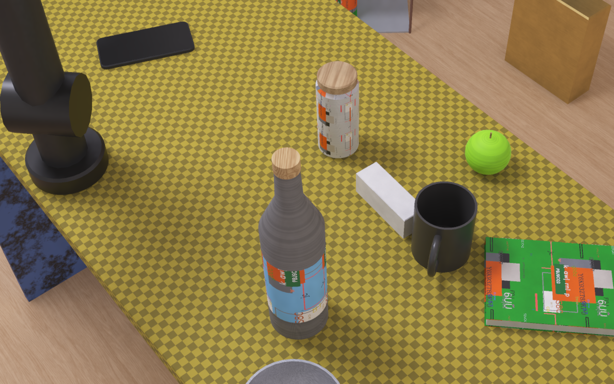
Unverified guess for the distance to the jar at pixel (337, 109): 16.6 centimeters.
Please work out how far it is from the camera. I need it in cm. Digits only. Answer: 127.7
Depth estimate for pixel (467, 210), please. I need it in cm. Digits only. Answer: 121.5
